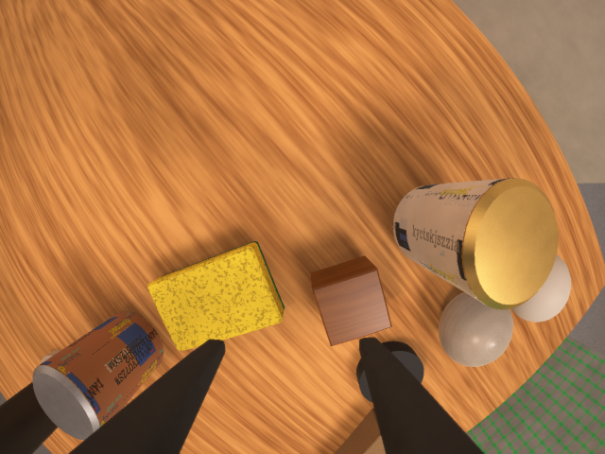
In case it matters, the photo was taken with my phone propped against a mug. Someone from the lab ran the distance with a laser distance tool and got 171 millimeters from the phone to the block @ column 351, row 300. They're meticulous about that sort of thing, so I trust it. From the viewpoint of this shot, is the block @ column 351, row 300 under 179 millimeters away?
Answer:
yes
